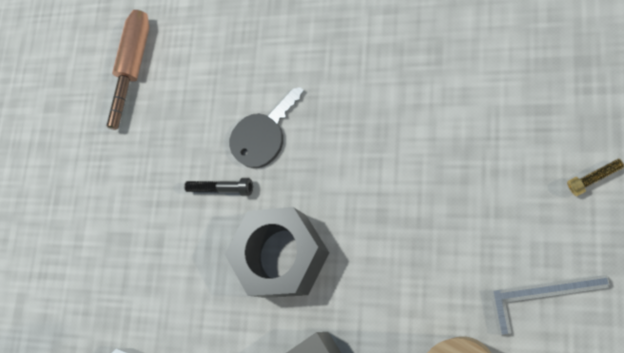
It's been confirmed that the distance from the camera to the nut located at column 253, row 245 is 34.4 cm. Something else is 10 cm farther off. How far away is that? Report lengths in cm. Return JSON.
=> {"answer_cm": 44.4}
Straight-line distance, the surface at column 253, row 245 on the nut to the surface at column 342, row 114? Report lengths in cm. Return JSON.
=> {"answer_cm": 9.7}
